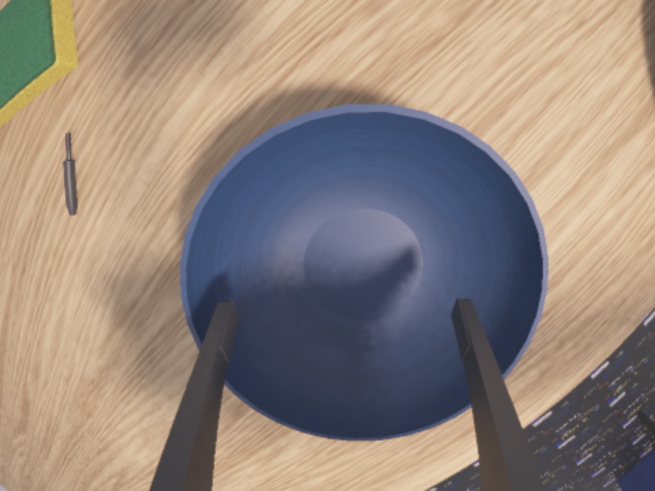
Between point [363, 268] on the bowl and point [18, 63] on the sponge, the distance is 25.6 centimetres.
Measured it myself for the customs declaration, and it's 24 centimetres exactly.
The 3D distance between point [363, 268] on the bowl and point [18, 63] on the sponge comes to 24 centimetres.
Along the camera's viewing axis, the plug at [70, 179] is 16.9 centimetres out.
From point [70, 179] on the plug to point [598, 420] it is 173.1 centimetres.
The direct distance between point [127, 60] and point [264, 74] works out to 8.3 centimetres.
